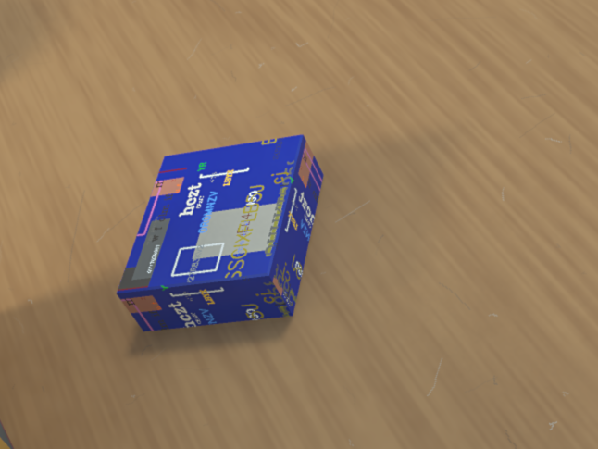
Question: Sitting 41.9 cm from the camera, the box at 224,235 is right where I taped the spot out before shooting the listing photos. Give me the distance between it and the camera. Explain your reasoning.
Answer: Depth: about 41.9 cm (from the question)
So the depth is 41.9 cm.
